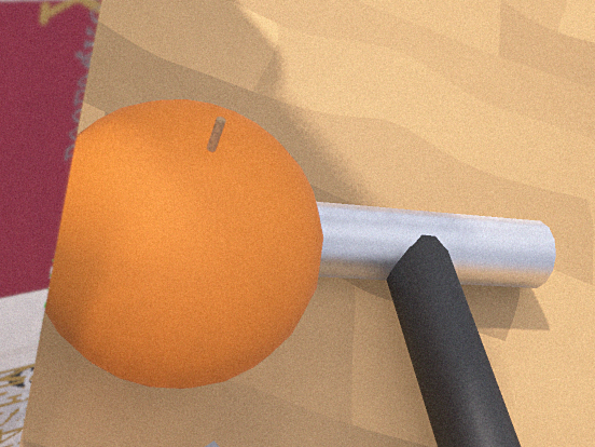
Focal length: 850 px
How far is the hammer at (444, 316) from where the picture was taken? about 282 mm
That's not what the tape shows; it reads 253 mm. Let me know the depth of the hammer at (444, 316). 253 mm
